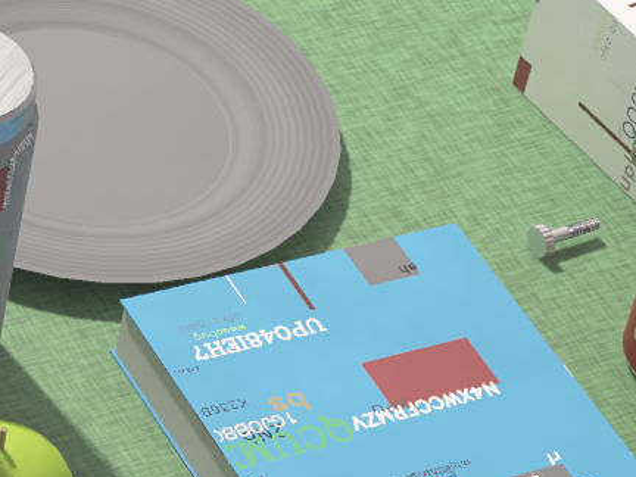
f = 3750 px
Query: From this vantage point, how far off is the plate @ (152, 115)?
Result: 166 cm.
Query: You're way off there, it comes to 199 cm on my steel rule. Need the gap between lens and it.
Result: 199 cm.
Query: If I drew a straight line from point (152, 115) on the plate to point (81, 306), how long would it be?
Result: 15 cm.
